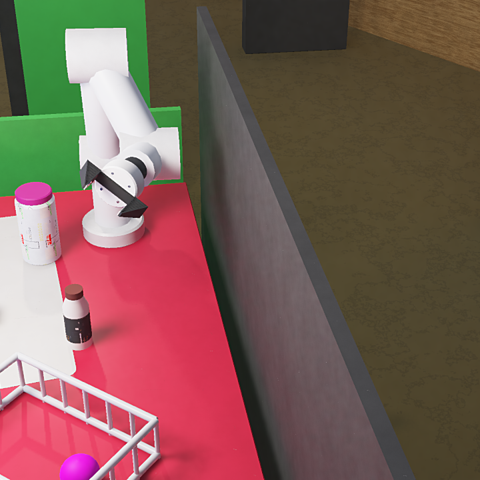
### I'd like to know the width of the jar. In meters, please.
about 0.07 m

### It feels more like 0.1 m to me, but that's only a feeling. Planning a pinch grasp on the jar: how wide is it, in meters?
about 0.07 m

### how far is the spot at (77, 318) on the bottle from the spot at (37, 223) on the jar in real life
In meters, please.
about 0.27 m

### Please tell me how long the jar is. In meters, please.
about 0.16 m

